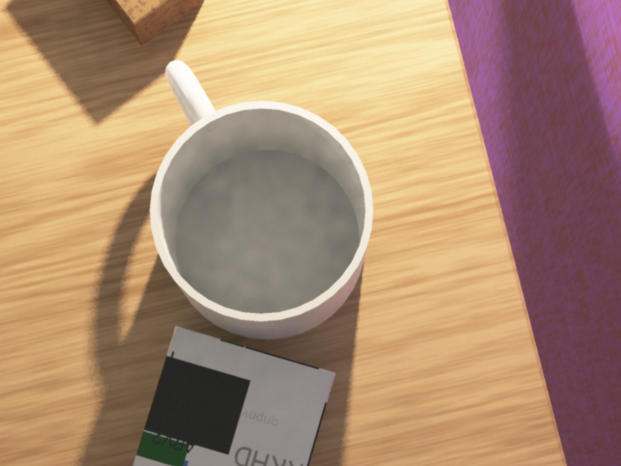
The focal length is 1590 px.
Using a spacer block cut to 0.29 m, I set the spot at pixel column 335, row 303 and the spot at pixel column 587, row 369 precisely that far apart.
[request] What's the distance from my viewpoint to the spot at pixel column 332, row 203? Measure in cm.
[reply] 66.4 centimetres
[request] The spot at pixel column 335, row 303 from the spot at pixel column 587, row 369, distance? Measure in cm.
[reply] 29 centimetres
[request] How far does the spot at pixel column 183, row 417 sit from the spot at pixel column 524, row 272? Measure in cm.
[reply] 42.4 centimetres
